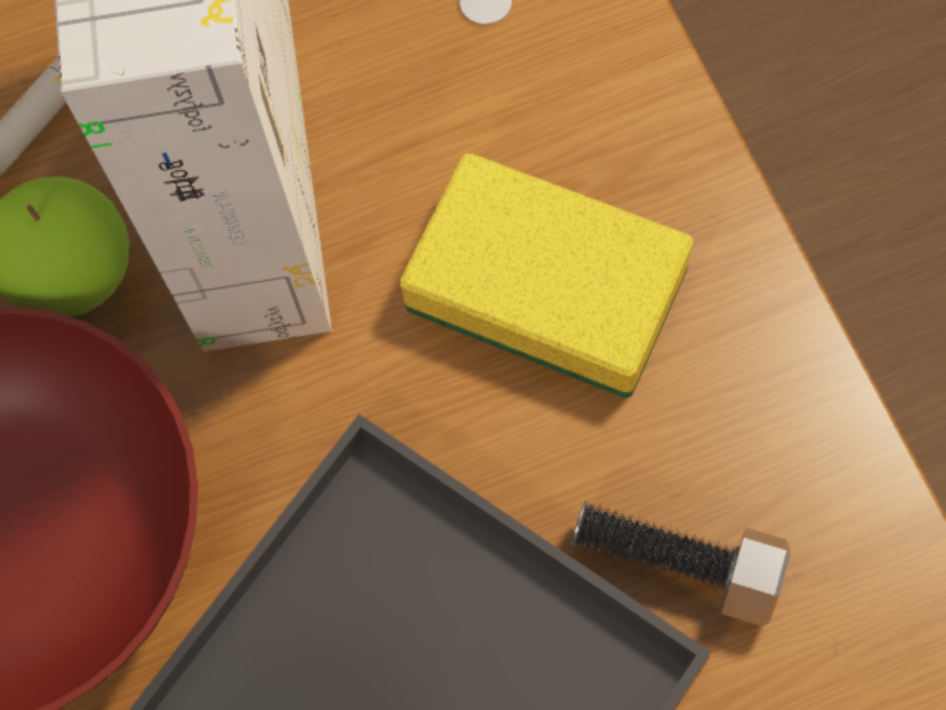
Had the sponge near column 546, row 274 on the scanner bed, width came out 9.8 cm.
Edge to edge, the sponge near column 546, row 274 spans 9.8 cm.
